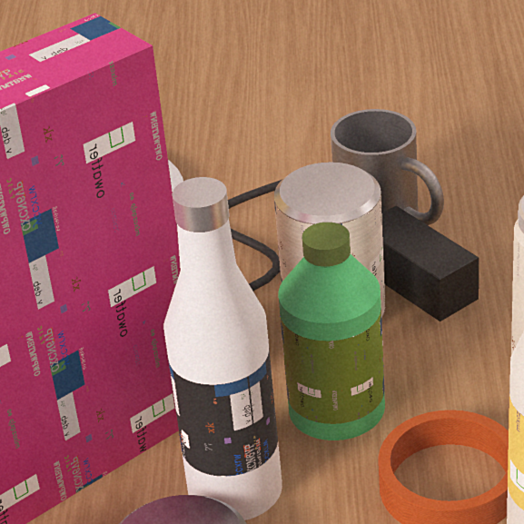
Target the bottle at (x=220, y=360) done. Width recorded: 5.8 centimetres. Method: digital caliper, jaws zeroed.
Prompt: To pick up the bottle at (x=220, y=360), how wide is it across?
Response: 5.8 centimetres

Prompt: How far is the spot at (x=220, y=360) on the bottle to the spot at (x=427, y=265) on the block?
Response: 26 centimetres

